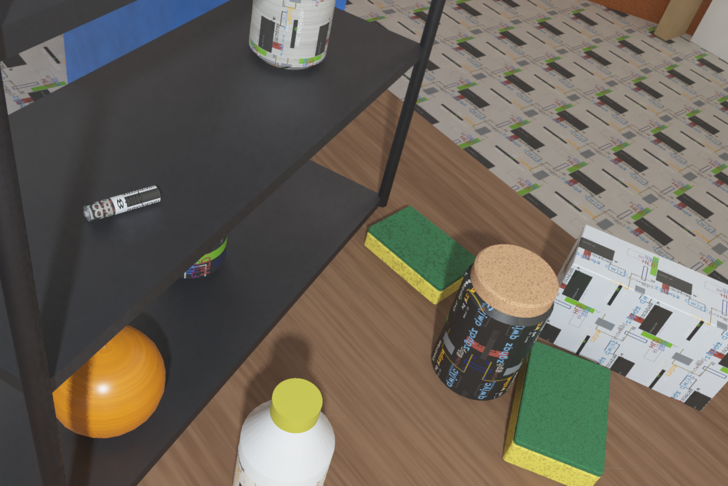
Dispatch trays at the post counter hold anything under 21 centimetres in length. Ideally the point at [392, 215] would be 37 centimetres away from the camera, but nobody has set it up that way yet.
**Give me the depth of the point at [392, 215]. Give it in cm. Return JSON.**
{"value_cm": 74.9}

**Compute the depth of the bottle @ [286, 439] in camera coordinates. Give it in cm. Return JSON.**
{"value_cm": 43}

